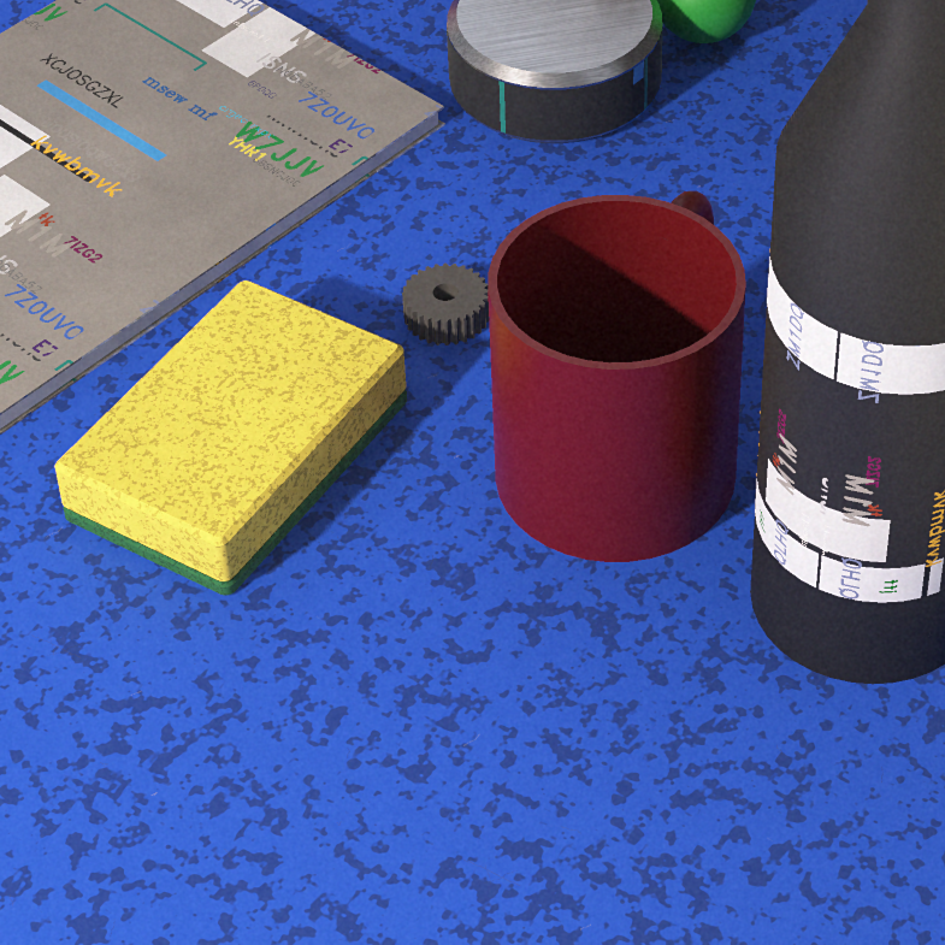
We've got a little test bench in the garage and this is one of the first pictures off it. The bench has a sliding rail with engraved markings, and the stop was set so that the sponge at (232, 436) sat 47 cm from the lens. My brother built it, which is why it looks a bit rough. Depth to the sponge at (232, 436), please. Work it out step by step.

Distance from the camera ≈ 47.0 cm (as stated)
No estimate is needed, so the answer is 47.0 cm.
